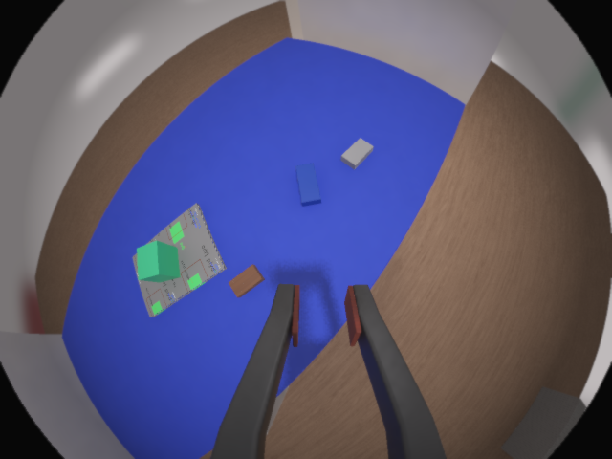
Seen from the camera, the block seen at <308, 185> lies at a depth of 0.284 meters.
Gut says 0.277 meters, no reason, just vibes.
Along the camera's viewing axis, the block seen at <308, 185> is 0.284 meters out.
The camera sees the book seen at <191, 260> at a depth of 0.279 meters.
